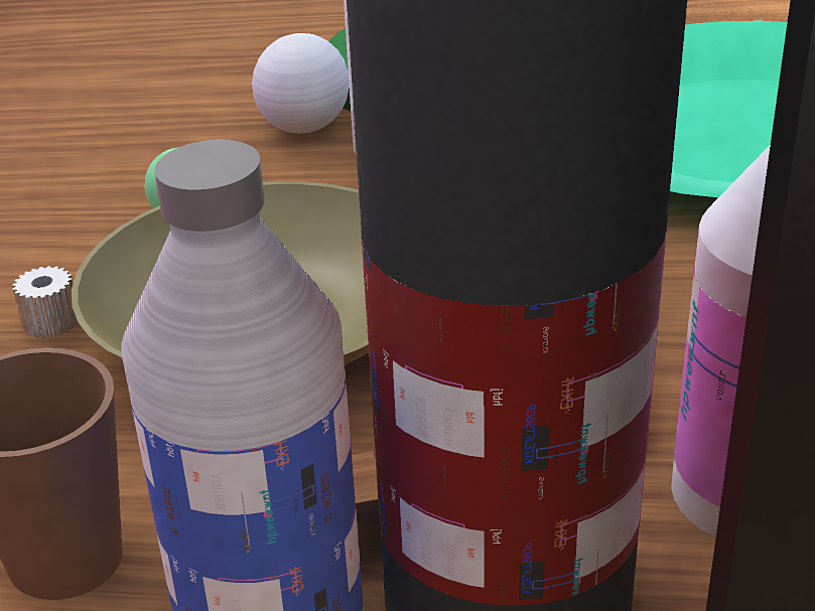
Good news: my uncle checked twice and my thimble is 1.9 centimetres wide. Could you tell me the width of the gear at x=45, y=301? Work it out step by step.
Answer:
Distance from the camera ≈ 67.4 cm
Endpoints: (18, 309), (70, 296)
Apparent size = √((70 - 18)² + (309 - 296)²) = 54 px
Focal length ≈ 1380 px
Physical size = distance from the camera × apparent size / focal length = 67.4 × 54 / 1380 = 2.6 cm
